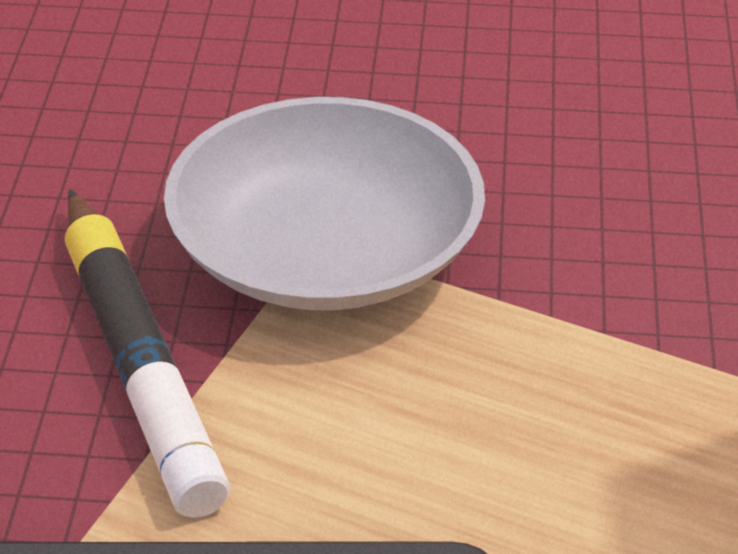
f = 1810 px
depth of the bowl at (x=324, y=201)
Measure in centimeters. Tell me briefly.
That's 49.1 cm.
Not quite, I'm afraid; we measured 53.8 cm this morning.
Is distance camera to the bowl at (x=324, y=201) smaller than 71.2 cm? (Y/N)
Y.
